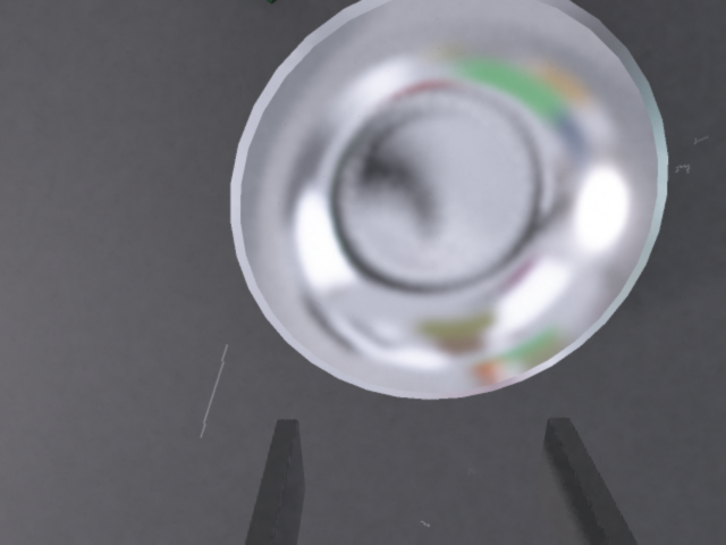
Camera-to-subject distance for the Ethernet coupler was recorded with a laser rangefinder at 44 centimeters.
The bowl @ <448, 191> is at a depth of 17.7 centimeters.
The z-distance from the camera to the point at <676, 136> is 17.5 centimeters.
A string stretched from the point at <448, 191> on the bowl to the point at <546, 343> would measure 6.7 centimeters.
